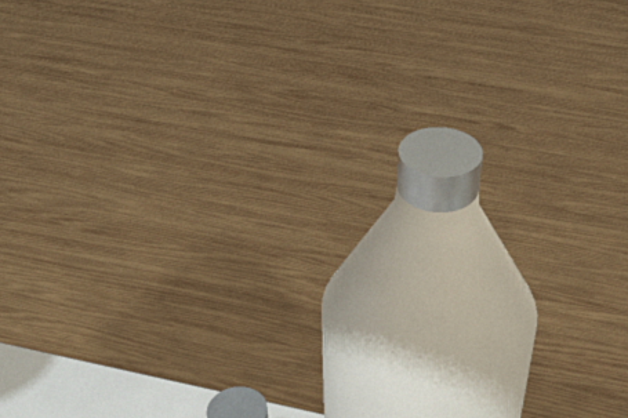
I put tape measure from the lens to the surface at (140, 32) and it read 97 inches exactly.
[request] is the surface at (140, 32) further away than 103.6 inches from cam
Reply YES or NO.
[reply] NO
